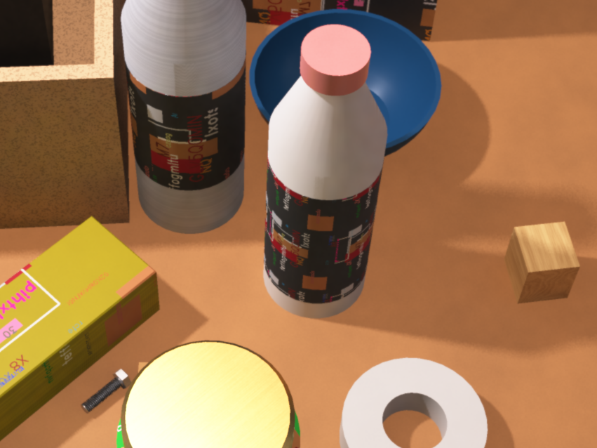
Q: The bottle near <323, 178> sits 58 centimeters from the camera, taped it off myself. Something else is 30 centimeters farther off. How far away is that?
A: 88 centimeters.
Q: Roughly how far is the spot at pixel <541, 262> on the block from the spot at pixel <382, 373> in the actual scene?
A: Approximately 10.6 centimeters.
